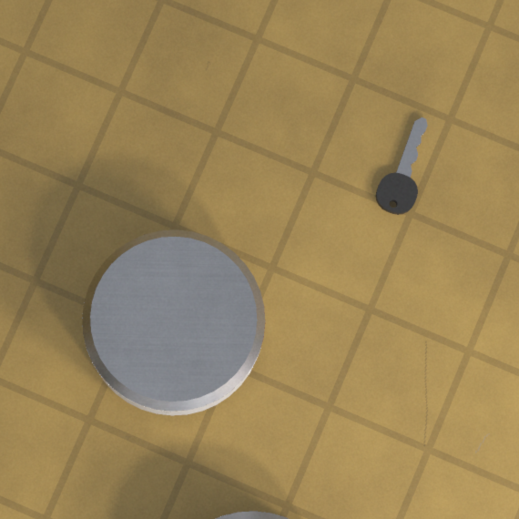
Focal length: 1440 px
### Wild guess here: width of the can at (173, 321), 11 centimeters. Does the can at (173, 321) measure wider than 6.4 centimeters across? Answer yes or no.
yes

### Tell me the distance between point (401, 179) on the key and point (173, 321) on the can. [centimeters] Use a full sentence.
The 3D distance between point (401, 179) on the key and point (173, 321) on the can comes to 13.8 centimeters.

